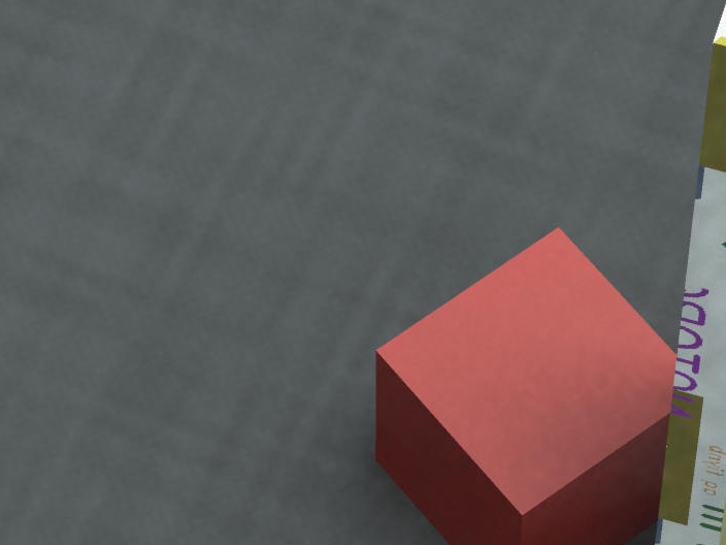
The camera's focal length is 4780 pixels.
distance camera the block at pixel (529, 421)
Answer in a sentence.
It's 787 millimetres away.

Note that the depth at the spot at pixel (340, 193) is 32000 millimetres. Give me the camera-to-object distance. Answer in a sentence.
About 854 millimetres, going by the photo. Is 32000 millimetres a typo?

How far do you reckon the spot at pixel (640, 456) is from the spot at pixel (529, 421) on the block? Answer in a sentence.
They're about 21 millimetres apart.

